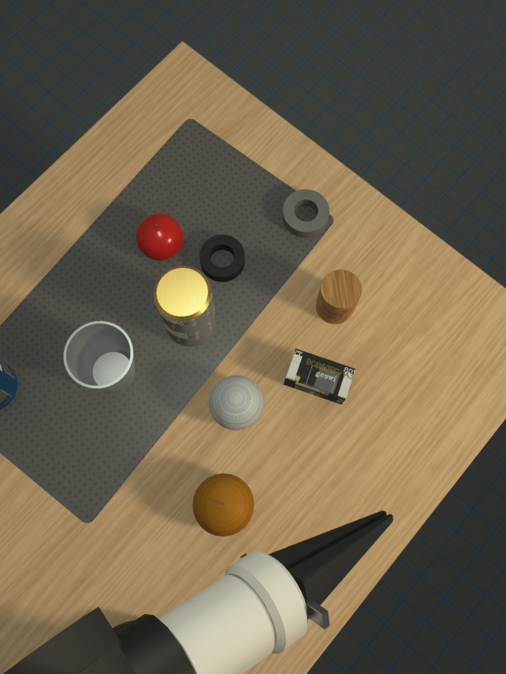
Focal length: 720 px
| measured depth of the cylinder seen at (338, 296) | 0.868 meters |
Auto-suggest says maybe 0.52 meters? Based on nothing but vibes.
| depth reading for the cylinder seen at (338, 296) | 0.868 meters |
